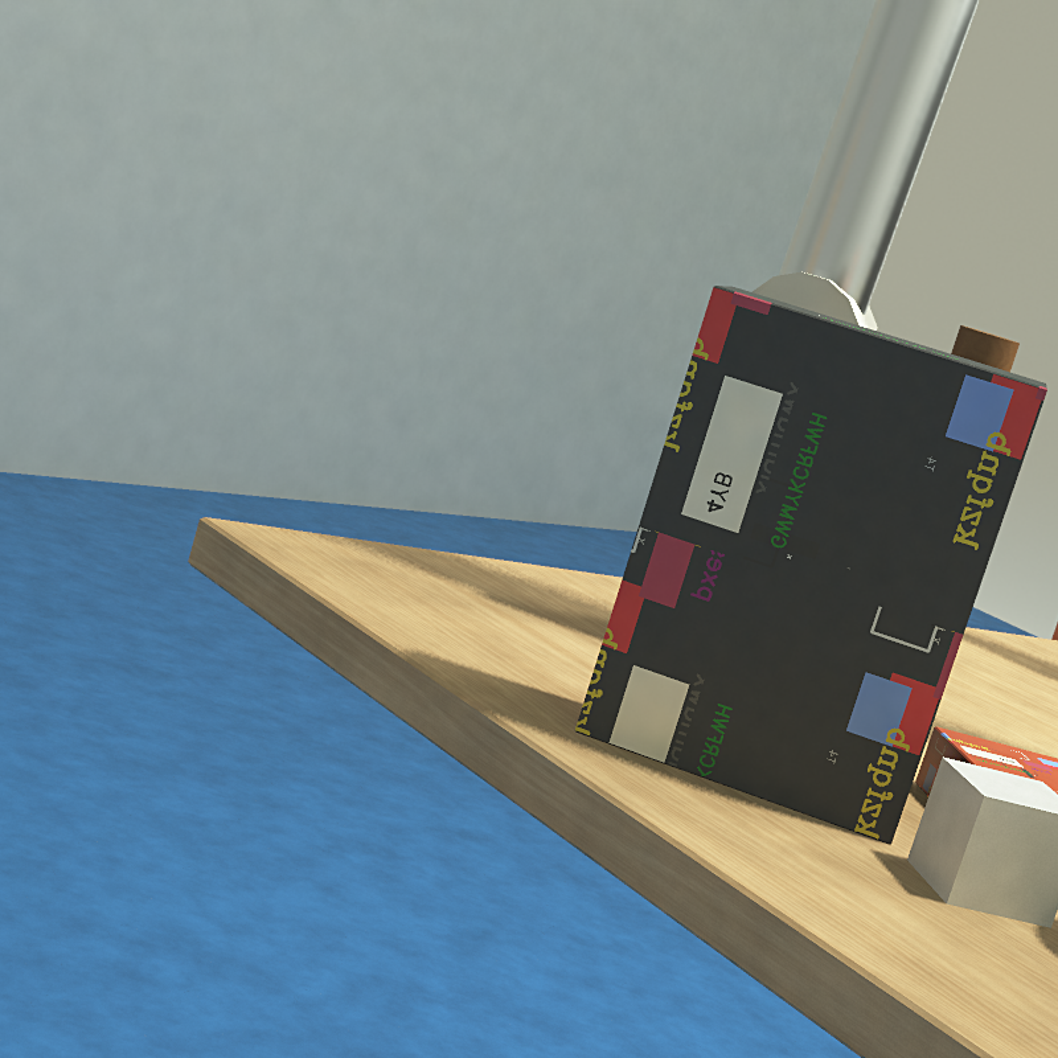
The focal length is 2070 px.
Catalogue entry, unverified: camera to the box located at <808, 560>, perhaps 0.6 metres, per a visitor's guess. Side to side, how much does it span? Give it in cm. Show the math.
Depth: about 93.8 cm
Edges: (646, 506), (969, 614)
Span in the image = sqrt((969 - 646)^2 + (614 - 506)^2) = 341 px
Real span = depth * span in the image / focal length = 93.8 * 341 / 2070 = 15.5 cm
